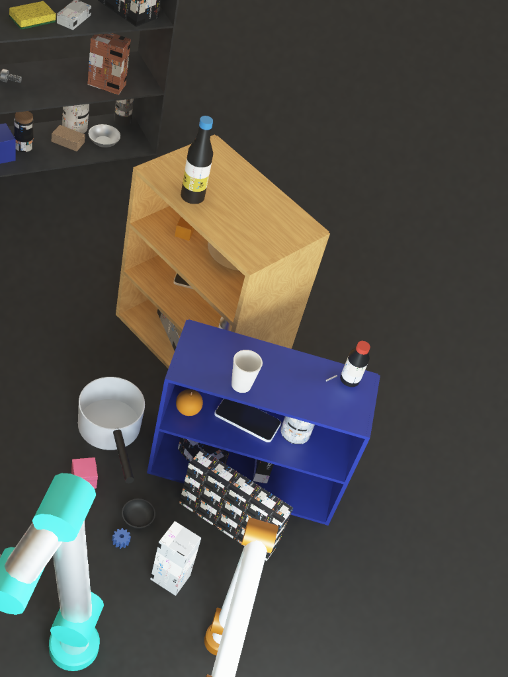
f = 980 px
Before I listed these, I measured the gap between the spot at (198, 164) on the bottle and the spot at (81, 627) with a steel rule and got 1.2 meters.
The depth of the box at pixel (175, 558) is 2.46 meters.
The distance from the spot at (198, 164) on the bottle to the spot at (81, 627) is 1.2 meters.
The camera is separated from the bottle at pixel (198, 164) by 2.58 meters.
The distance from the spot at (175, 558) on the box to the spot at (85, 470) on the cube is 0.41 meters.
